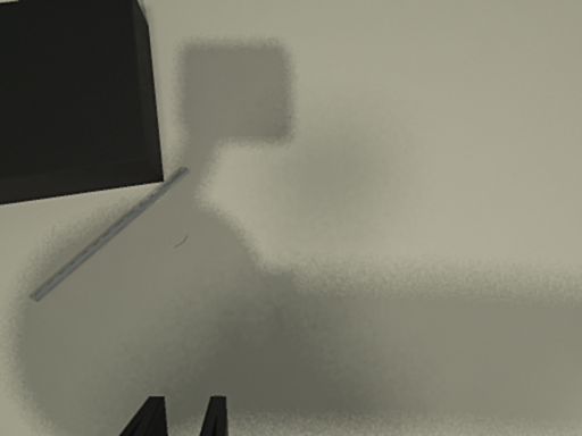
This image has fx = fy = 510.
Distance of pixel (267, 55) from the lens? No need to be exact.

About 24 cm.

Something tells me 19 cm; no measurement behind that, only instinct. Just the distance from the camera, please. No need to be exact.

About 24 cm.

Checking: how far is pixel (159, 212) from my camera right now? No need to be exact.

About 22 cm.

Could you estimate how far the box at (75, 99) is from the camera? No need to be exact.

About 20 cm.

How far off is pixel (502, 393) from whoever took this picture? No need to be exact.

About 20 cm.

